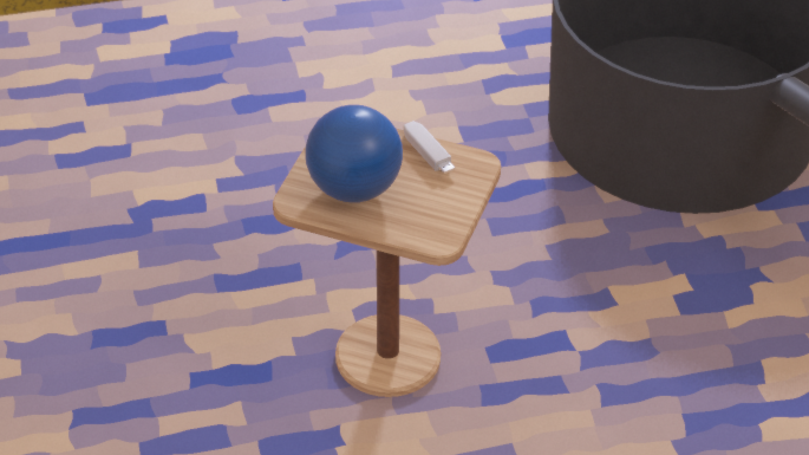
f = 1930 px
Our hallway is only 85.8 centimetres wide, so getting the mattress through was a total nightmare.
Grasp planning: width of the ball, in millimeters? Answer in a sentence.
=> Width-wise, the ball comes in at 56 mm.
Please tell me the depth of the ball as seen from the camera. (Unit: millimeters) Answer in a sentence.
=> The distance between the lens and the ball is 1093 mm.
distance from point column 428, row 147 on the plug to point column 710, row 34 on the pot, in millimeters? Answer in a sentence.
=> Point column 428, row 147 on the plug and point column 710, row 34 on the pot are 401 mm apart.
